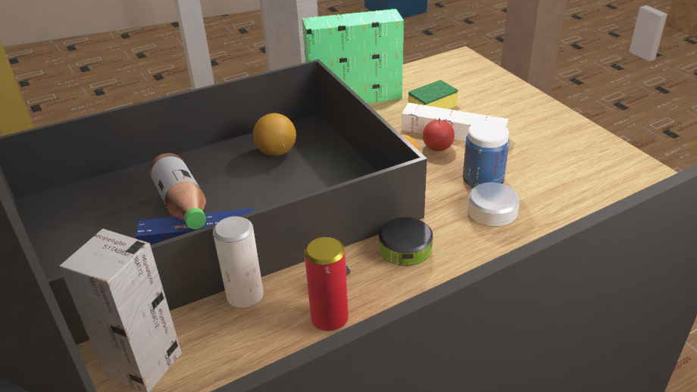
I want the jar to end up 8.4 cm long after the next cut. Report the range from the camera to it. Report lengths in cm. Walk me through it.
Physical size ≈ 10.8 cm
Edge pixels: (483, 183), (489, 120)
Size in the image = √((489 − 483)² + (183 − 120)²) = 63 px
Focal length ≈ 680 px
Depth = focal length × physical size / size in the image = 680 × 10.8 / 63 = 116.6 cm
